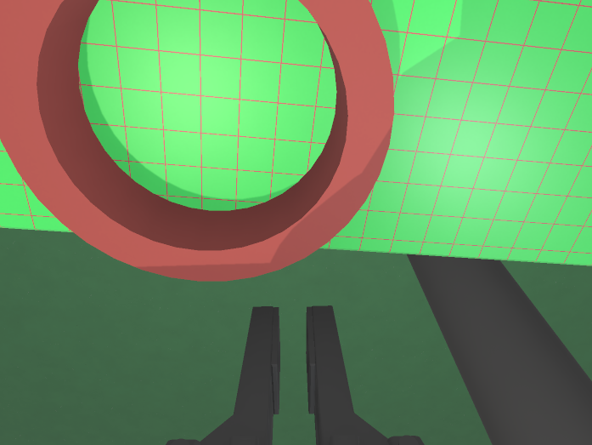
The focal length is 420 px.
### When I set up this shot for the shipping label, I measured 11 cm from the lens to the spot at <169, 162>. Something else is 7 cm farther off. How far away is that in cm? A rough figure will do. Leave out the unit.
18

